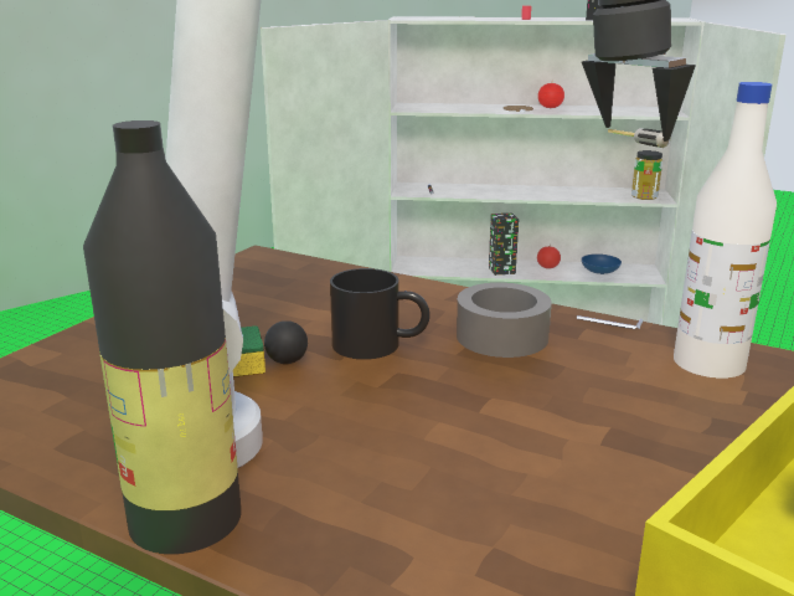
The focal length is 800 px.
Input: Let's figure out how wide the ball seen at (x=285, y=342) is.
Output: Roughly 45mm
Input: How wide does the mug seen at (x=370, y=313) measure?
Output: Roughly 109mm
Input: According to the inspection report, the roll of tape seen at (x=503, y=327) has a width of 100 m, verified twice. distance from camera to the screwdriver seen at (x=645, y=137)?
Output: Roughly 695mm
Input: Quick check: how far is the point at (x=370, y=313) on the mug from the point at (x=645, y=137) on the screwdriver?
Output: Roughly 341mm
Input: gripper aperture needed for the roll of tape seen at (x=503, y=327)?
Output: It looks closer to 105mm, so I'd double-check that 100 m.
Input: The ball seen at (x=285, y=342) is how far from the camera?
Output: Roughly 854mm
